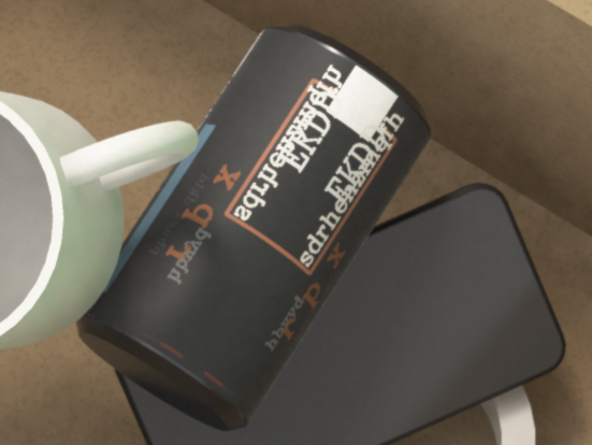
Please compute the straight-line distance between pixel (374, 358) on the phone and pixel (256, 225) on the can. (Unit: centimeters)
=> 8.7 cm
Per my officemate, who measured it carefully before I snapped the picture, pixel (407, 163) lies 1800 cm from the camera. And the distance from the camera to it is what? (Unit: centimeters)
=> 1800 cm can't be right. It looks like about 106.1 cm.
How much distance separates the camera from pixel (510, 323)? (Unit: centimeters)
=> 109.9 cm
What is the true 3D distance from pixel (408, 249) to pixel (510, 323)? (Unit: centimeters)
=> 4.3 cm
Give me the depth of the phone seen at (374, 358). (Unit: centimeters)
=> 109.5 cm
